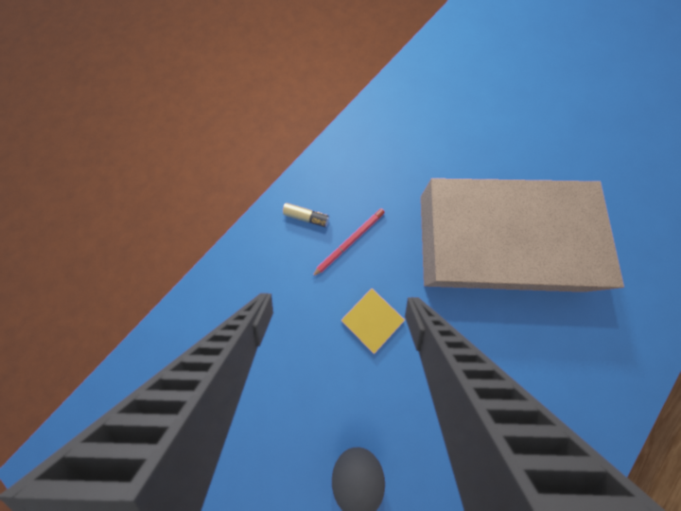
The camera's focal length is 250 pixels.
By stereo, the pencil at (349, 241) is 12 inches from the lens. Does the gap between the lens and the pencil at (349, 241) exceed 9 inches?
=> Yes
